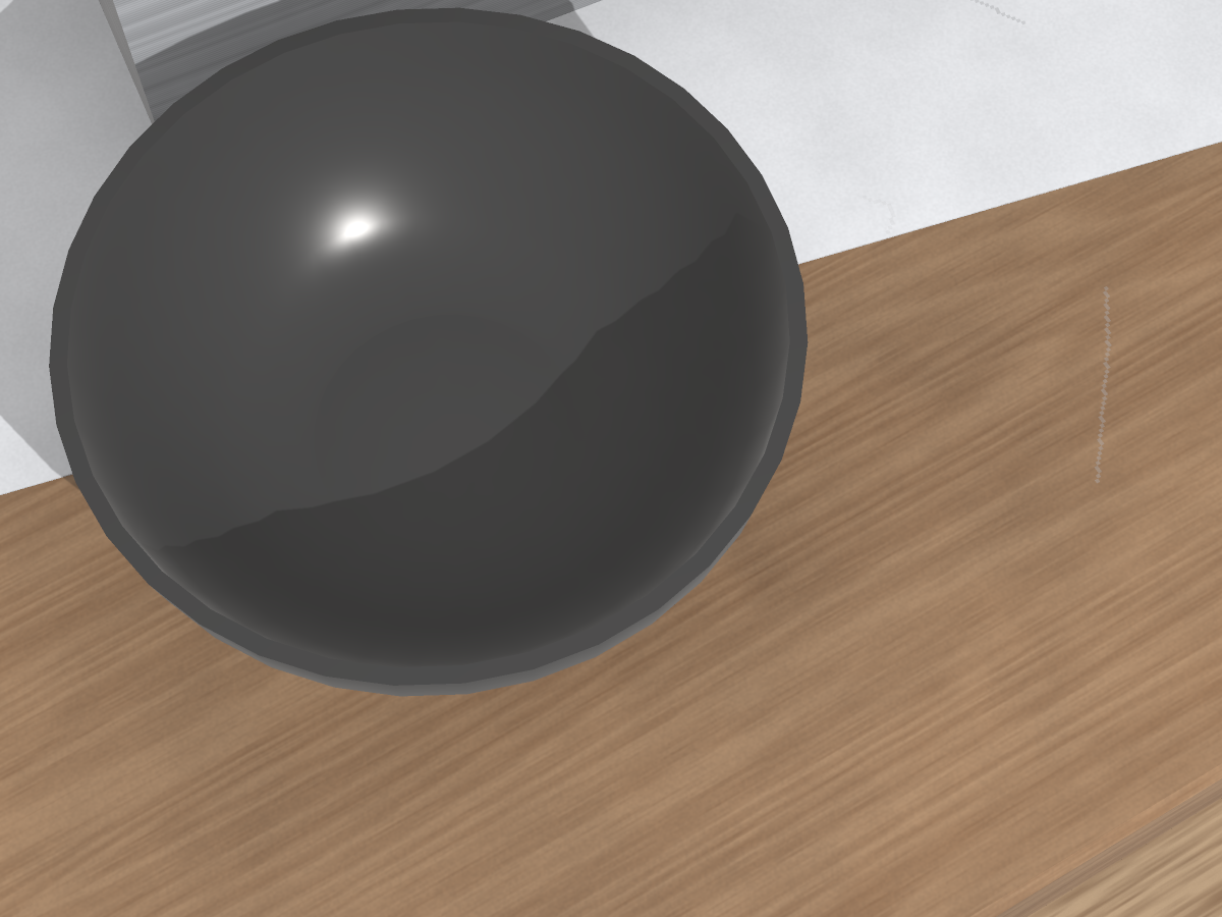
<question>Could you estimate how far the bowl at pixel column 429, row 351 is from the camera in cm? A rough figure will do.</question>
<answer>44 cm</answer>
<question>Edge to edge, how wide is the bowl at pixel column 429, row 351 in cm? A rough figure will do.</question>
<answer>13 cm</answer>
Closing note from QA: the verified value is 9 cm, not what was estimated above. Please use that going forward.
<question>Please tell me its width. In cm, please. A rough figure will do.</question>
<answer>9 cm</answer>
